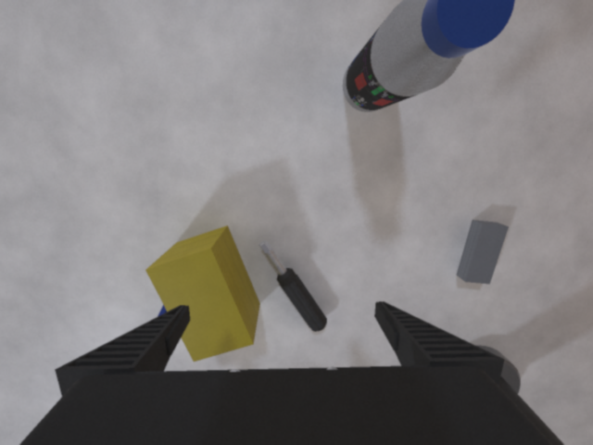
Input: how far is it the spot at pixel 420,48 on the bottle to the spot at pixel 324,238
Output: ~18.5 cm.
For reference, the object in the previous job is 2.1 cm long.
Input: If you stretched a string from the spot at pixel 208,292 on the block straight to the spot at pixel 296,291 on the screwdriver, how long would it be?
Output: ~9 cm.
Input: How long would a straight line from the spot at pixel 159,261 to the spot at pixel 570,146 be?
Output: ~38.9 cm.
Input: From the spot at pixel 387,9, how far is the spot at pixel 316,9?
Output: ~5.9 cm.
